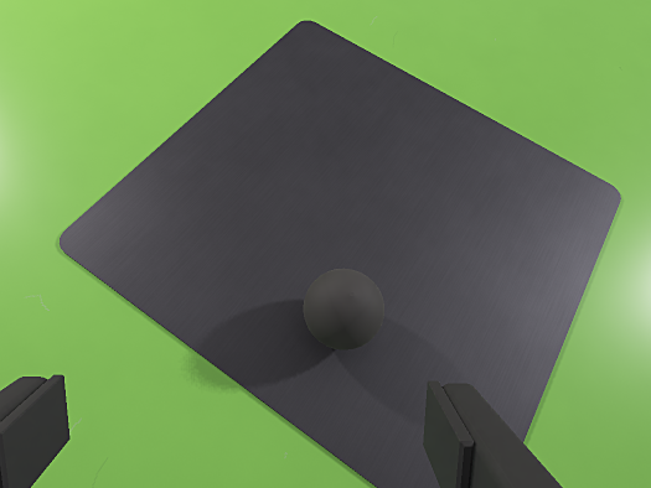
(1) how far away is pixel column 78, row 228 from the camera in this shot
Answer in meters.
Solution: 0.28 m
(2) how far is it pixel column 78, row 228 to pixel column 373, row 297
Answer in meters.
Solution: 0.18 m
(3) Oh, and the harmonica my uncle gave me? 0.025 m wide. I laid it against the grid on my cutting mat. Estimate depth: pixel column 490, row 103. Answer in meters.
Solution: 0.38 m
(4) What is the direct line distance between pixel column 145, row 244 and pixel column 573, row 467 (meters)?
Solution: 0.27 m
